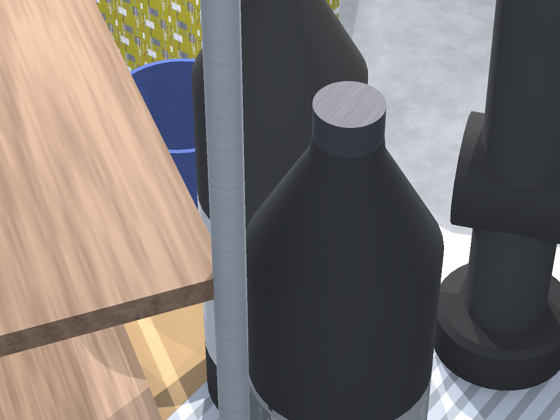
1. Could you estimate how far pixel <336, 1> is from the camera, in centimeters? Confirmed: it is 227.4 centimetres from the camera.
227.4 centimeters
